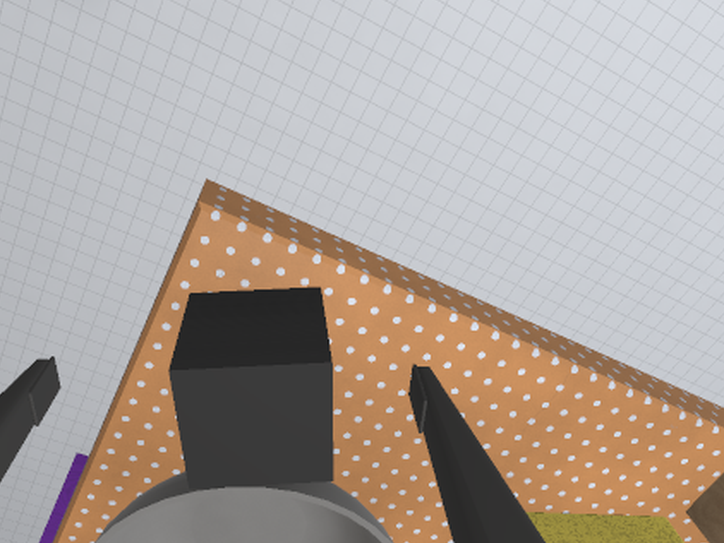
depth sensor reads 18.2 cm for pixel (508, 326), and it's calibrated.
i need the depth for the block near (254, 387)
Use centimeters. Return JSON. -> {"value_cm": 12.7}
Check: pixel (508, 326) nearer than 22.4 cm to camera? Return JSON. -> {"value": true}
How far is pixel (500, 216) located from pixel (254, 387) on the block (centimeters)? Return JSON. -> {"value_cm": 56}
